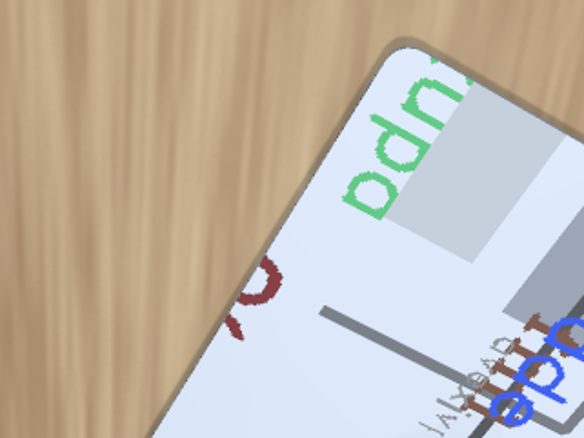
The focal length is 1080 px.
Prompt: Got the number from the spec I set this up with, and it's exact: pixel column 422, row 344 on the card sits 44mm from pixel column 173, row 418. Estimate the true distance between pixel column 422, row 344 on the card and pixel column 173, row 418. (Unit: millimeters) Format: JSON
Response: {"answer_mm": 44}

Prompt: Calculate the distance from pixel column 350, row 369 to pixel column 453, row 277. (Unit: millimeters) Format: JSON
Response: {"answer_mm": 24}

